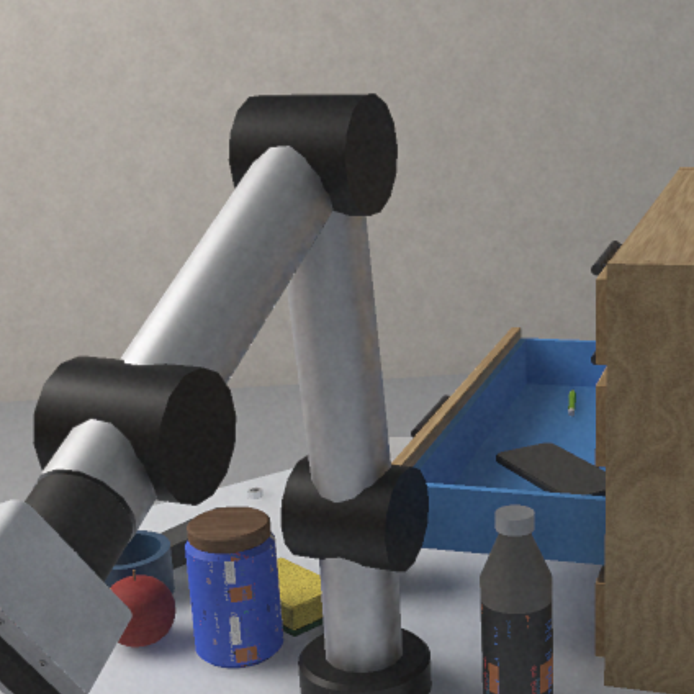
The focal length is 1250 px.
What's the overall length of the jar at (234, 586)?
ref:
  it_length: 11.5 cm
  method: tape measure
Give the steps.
True size ≈ 11.5 cm, as given
Answer: 11.5 cm
